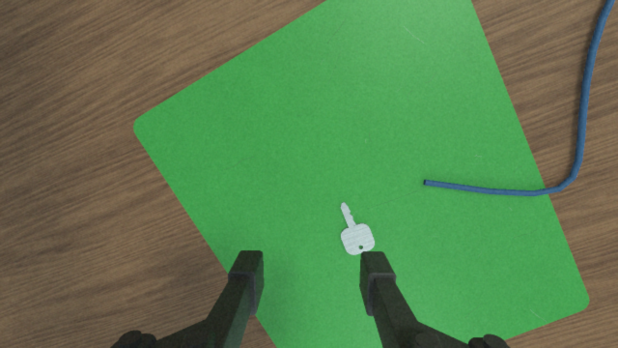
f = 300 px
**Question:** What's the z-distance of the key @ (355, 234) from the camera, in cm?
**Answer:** Looks like 25.8 cm.

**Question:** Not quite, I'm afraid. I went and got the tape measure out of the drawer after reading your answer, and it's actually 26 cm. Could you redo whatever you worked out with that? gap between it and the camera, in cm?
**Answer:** It's 26 cm, as stated.

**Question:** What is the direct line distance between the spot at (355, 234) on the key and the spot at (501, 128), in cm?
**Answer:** It comes to 14.4 cm.

